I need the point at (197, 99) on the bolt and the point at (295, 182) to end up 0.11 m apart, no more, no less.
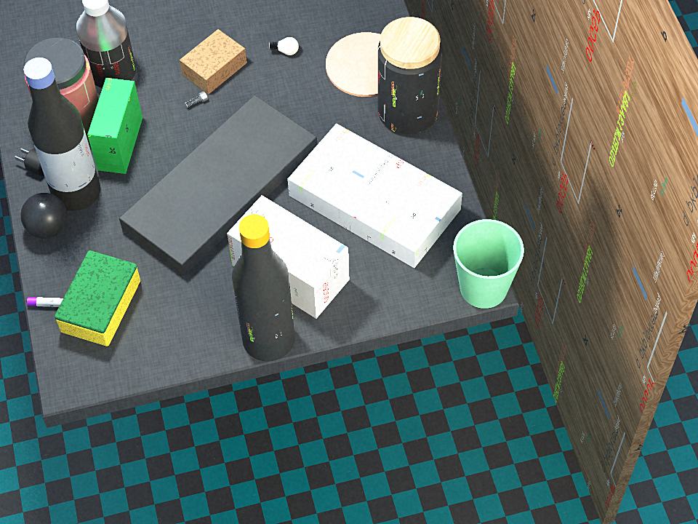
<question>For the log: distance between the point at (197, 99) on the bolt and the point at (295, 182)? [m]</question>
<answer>0.2</answer>
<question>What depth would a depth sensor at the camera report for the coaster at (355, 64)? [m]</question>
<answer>1.83</answer>
